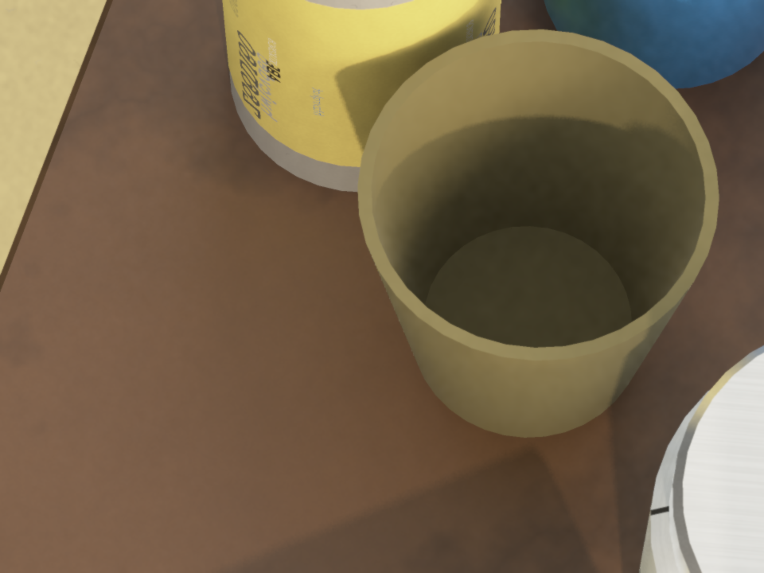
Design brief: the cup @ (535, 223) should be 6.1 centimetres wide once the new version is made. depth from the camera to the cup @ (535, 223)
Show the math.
Physical span ~ 7.9 cm
Edge pixels: (386, 292), (711, 153)
Span in the image = sqrt((711 - 386)**2 + (292 - 153)**2) = 353 px
Focal length ~ 3890 px
Depth = focal length * physical span / span in the image = 3890 * 7.9 / 353 = 87.1 cm
